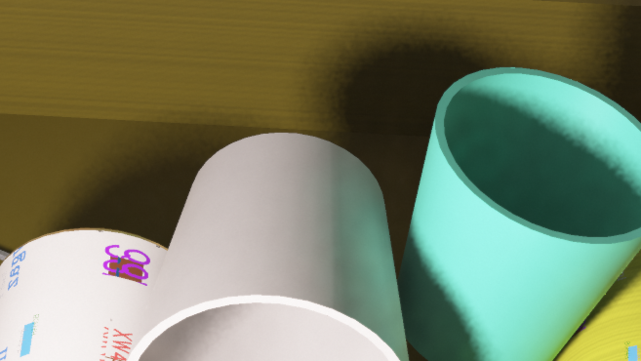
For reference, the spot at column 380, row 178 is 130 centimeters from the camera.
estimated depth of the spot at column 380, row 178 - 130 centimeters
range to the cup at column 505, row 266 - 111.2 centimeters
